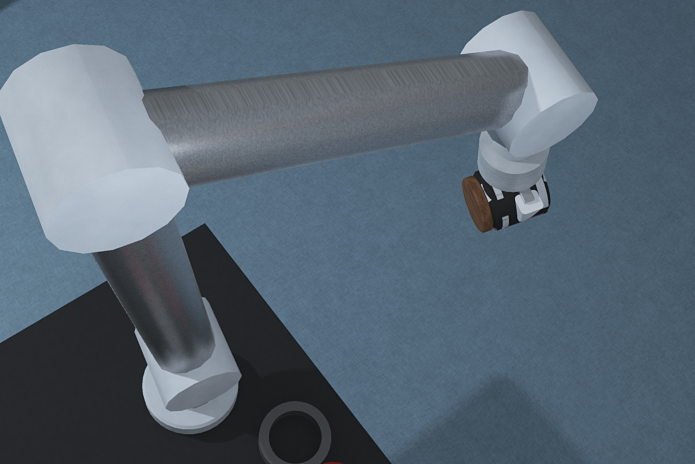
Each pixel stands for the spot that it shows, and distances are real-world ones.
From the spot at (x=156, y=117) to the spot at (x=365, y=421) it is 138cm.
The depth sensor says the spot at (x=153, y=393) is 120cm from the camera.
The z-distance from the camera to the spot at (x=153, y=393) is 120cm.
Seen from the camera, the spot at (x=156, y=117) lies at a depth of 61cm.
